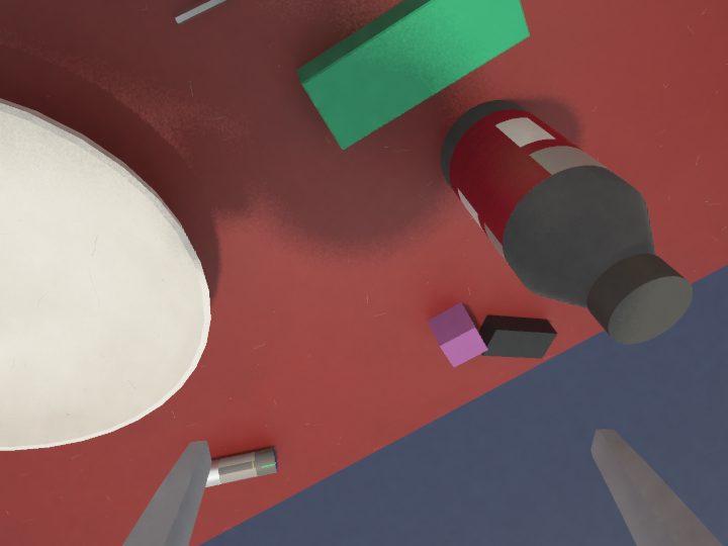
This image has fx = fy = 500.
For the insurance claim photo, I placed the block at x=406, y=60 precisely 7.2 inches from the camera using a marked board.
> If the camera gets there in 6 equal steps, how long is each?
1.2 inches
